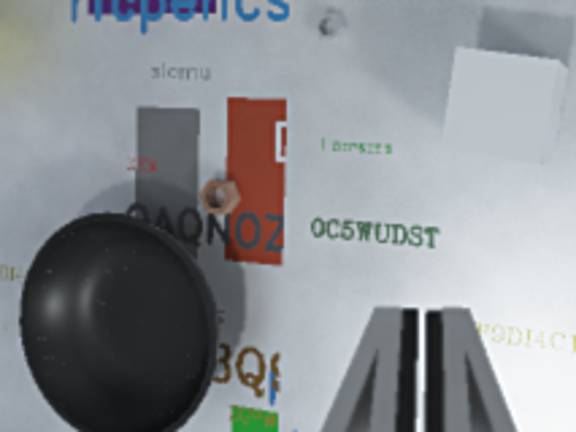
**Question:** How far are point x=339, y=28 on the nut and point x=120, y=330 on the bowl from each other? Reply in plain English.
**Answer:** Approximately 15.7 cm.

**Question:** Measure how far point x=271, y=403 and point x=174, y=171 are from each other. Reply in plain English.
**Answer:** roughly 10.1 cm

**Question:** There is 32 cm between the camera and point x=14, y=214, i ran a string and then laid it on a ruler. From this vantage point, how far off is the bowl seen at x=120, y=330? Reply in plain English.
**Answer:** That's 29.6 cm.

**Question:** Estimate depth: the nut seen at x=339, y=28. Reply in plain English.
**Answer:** Depth: 23.6 cm.

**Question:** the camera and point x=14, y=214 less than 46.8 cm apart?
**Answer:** Yes.

